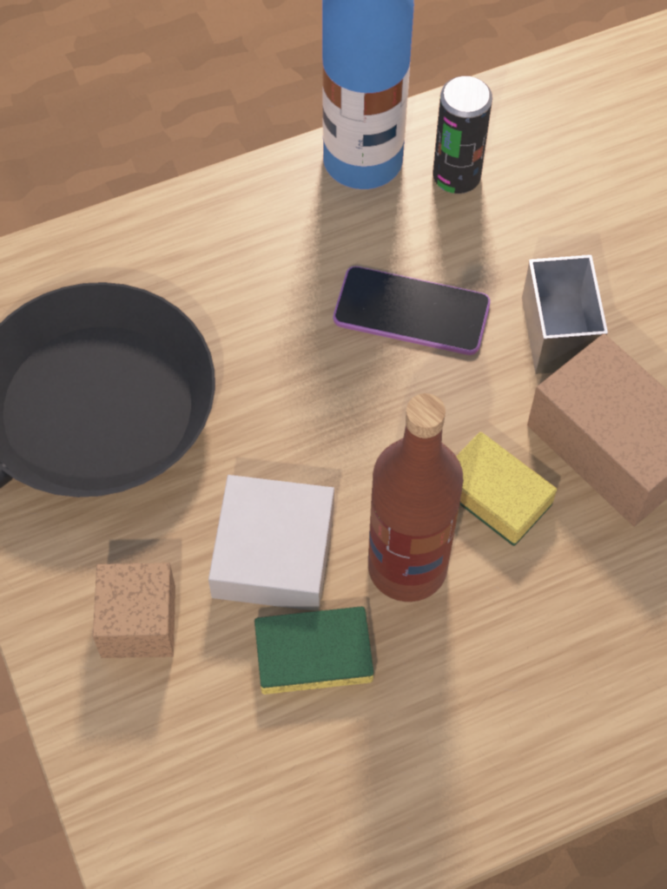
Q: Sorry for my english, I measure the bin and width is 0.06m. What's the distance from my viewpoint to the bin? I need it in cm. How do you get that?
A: True size = 6.0 cm (as stated)
Edge pixels: (525, 319), (601, 305)
Size in pixels = √((601 - 525)² + (319 - 305)²) = 77 px
Focal length ≈ 1510 px
Depth = focal length · true size / size in pixels = 1510 · 6.0 / 77 = 117.7 cm
